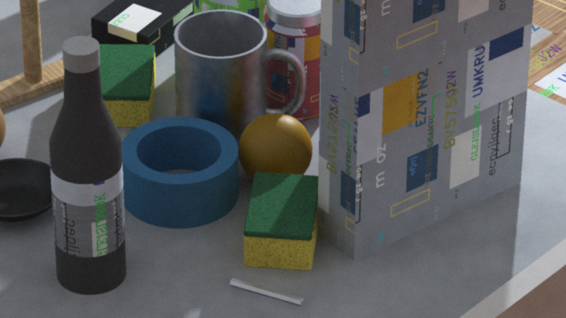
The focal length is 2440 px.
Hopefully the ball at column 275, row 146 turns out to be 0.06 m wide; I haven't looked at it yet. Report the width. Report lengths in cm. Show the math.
Distance from the camera ≈ 217.0 cm
Opposite edges: (238, 148), (311, 141)
Size in pixels = sqrt((311 - 238)^2 + (148 - 141)^2) = 73 px
Physical size = distance from the camera * size in pixels / focal length = 217.0 * 73 / 2440 = 6.5 cm
